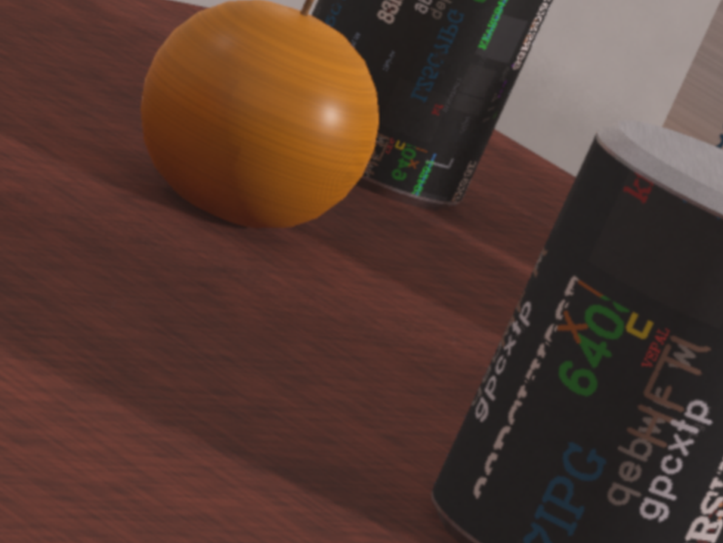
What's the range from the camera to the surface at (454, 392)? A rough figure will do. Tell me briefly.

Depth: 116 centimetres.

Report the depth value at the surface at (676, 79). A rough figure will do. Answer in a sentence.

That's 434 centimetres.

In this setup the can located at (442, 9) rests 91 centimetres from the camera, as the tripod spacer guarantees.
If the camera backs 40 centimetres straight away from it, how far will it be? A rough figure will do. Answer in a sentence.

It works out to 131 centimetres.

